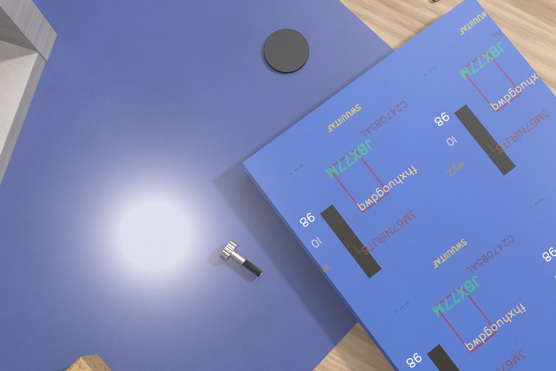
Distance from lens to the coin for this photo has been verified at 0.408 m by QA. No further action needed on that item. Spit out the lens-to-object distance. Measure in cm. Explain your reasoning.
Depth: about 40.8 cm (your figure)
There's nothing to calculate: the depth is 40.8 cm.
